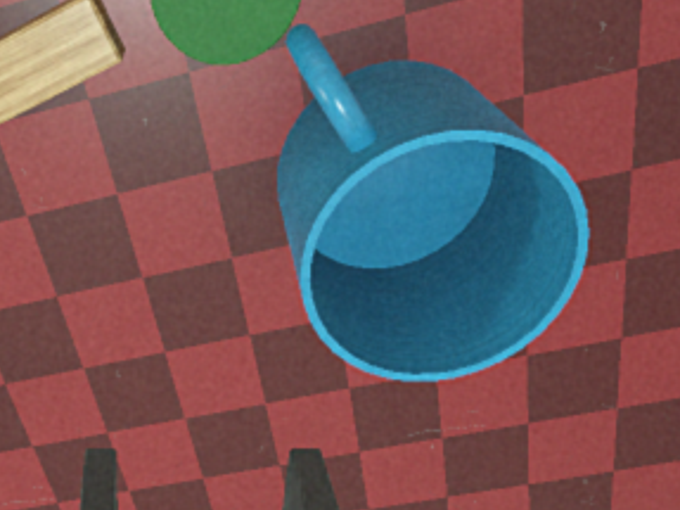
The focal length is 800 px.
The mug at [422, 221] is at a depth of 36.2 cm.
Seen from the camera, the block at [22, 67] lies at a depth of 28.7 cm.
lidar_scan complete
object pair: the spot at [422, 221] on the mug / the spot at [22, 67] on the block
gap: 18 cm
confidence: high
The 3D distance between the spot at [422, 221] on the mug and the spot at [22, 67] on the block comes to 18 cm.
